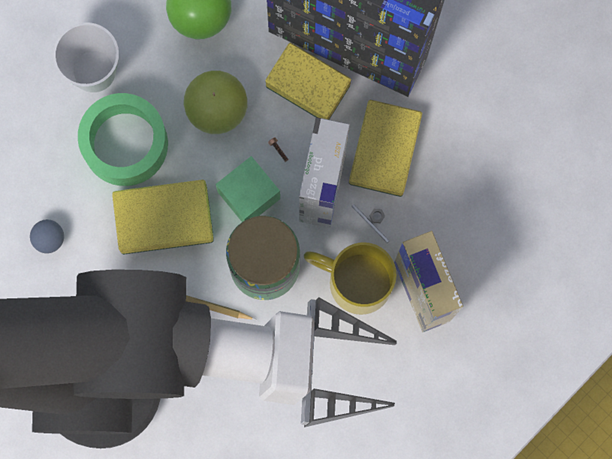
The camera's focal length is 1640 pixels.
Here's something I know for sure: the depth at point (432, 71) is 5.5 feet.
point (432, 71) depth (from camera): 5.5 feet
